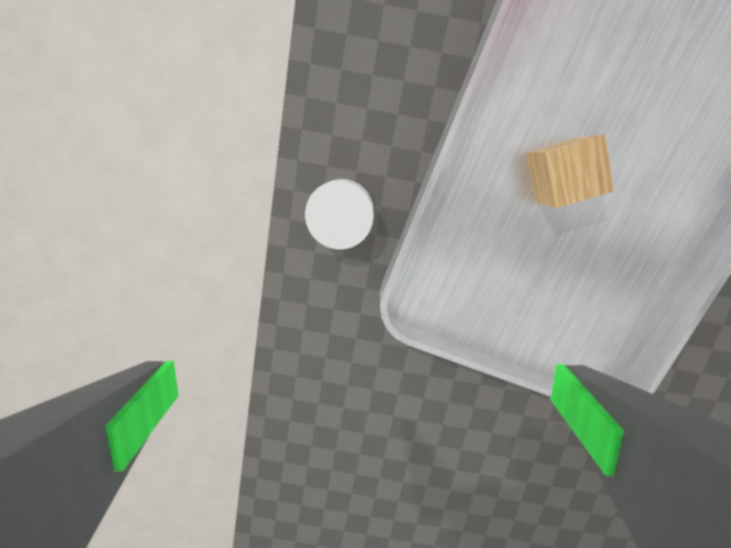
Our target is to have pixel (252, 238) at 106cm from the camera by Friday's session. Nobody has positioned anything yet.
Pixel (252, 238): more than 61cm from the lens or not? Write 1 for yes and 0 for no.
1

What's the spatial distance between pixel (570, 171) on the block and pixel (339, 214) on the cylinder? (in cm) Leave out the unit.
15

